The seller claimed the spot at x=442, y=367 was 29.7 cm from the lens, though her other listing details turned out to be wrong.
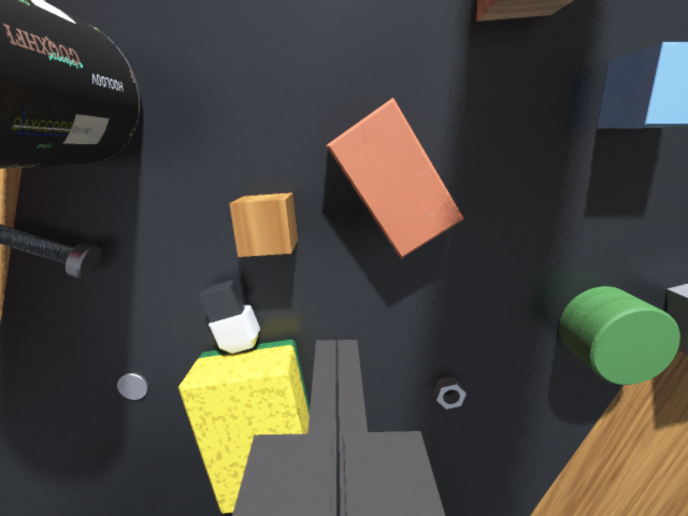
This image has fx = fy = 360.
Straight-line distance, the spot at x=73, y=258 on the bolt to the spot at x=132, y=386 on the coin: 9 cm.
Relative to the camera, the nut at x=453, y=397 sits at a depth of 22.9 cm.
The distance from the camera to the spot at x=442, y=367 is 22.7 cm.
